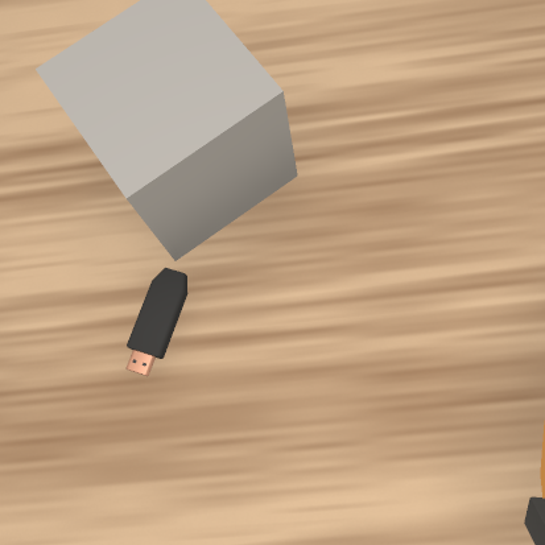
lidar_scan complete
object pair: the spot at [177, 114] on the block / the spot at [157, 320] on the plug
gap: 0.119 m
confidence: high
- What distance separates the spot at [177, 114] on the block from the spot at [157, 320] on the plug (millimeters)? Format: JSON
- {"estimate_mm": 119}
